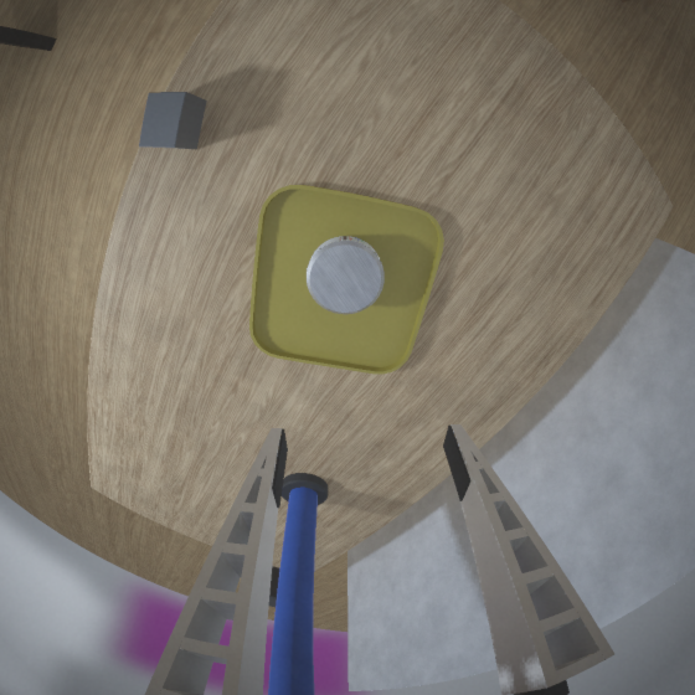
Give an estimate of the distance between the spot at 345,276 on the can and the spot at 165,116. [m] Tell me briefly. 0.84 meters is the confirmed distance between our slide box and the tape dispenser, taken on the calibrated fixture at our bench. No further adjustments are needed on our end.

The distance is about 0.261 meters.

